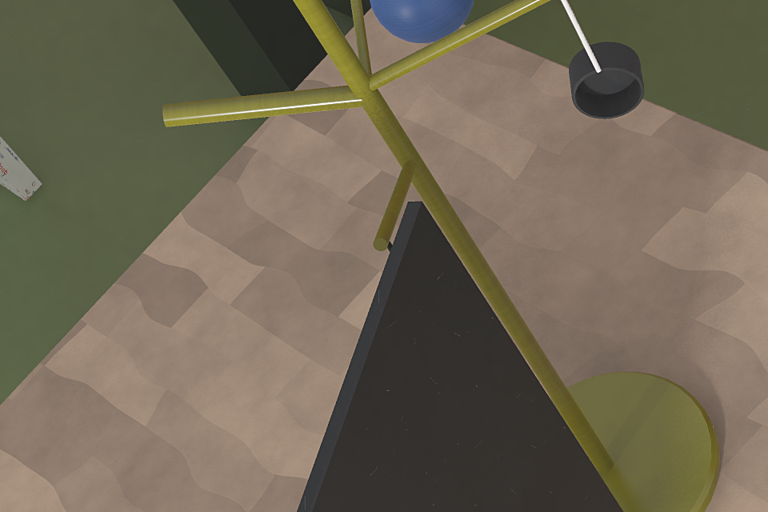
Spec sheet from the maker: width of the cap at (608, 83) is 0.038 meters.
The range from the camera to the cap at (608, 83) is 1.023 meters.
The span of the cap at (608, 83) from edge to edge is 0.038 meters.
